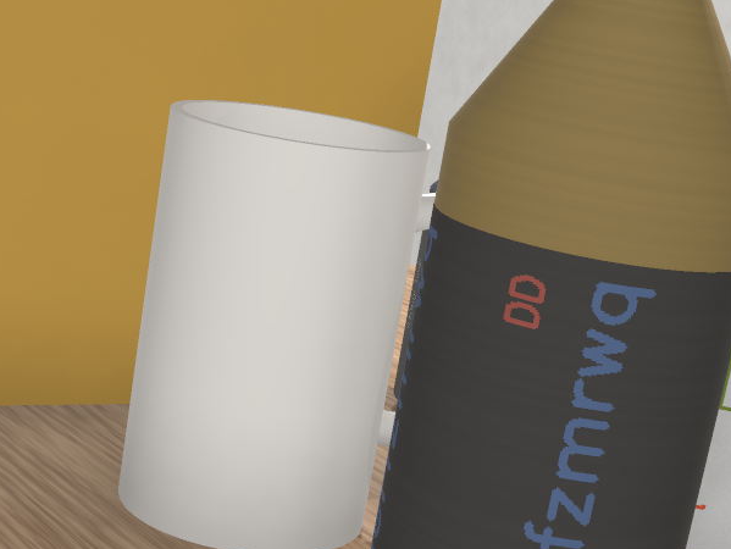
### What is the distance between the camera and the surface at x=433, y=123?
5.073 metres.

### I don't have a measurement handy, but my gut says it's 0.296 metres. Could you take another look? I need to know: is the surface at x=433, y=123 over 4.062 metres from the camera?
Yes.

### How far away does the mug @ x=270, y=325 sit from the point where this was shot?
0.392 metres.

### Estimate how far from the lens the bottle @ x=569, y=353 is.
0.309 metres.

